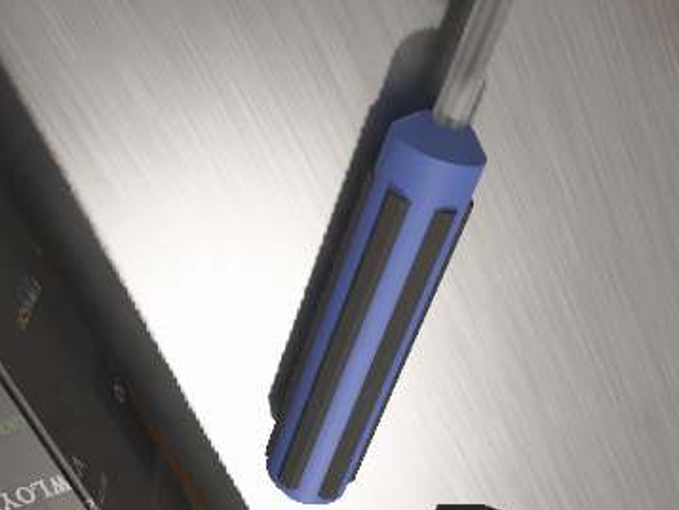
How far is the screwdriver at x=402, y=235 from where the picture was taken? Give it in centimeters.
12.8 cm
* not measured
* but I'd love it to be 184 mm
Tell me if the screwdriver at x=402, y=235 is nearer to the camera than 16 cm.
yep
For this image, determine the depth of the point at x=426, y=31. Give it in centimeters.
12.9 cm
